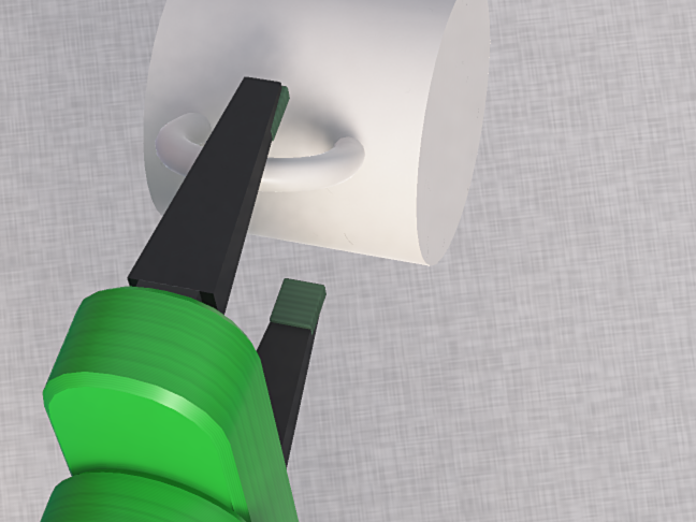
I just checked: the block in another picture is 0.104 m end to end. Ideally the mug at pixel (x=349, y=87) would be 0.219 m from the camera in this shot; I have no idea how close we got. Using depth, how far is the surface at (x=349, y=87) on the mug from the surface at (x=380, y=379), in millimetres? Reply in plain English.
The segment joining the surface at (x=349, y=87) on the mug and the surface at (x=380, y=379) has a length of 377 millimetres.
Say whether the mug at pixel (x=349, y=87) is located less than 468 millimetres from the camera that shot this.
no
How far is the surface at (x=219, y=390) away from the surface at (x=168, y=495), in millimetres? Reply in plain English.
A string stretched from the surface at (x=219, y=390) to the surface at (x=168, y=495) would measure 37 millimetres.
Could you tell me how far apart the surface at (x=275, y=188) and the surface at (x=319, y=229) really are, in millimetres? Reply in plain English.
The straight-line distance between the surface at (x=275, y=188) and the surface at (x=319, y=229) is 51 millimetres.
